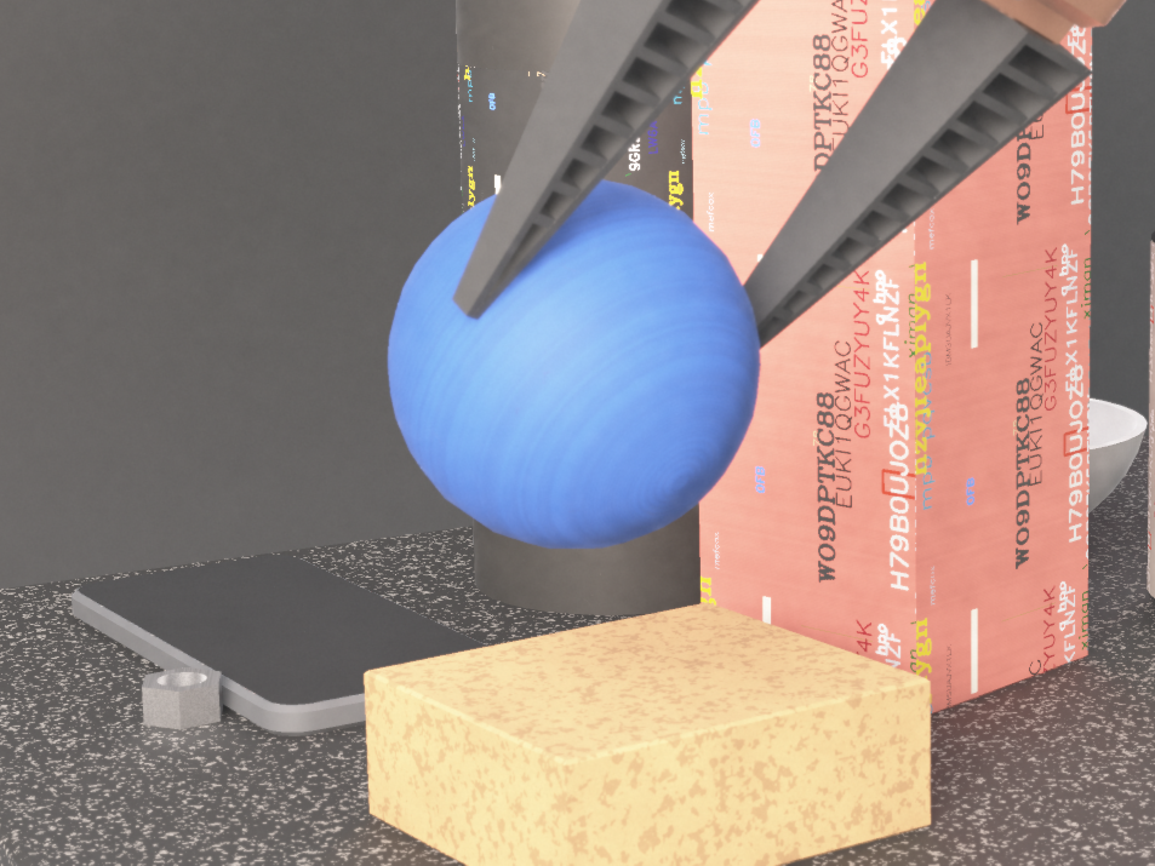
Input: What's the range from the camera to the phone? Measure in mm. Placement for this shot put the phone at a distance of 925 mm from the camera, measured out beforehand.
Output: 925
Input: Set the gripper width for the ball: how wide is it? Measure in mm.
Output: 76
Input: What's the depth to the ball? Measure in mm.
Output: 575
